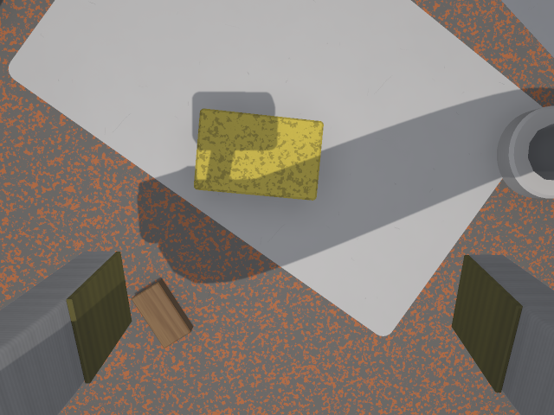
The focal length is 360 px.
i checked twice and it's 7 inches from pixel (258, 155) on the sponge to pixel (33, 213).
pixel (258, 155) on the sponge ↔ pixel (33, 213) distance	7 inches.
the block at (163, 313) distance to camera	11 inches.
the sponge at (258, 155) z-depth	10 inches.
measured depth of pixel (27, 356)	2 inches.
